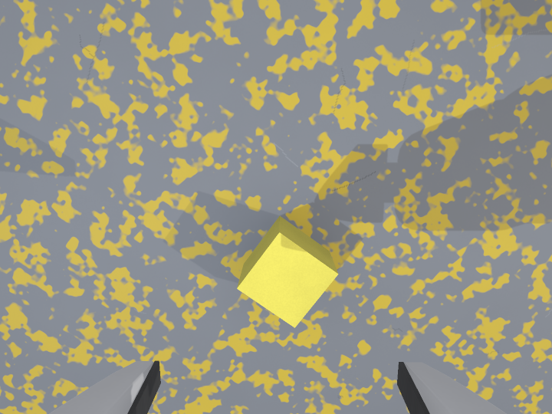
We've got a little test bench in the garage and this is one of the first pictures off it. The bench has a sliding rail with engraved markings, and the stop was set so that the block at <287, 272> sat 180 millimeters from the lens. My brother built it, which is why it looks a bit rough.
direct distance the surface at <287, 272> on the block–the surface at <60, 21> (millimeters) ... 166
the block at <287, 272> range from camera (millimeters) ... 180
